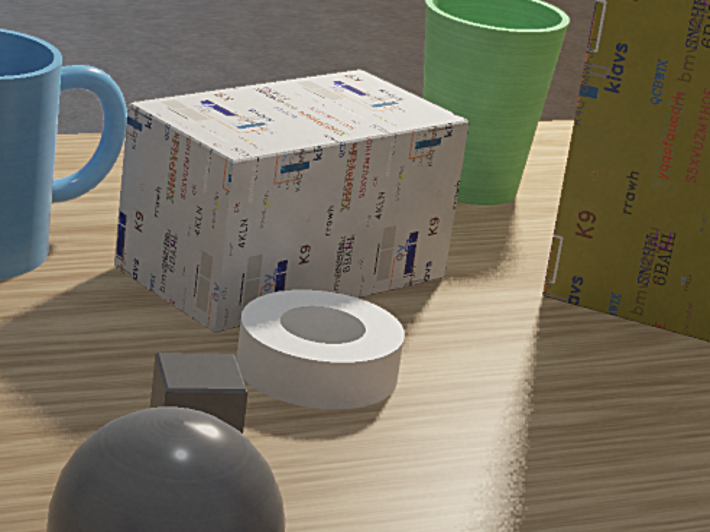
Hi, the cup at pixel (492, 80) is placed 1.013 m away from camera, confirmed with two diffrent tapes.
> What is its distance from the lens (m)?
1.013 m
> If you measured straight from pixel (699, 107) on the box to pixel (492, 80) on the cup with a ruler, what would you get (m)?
0.156 m
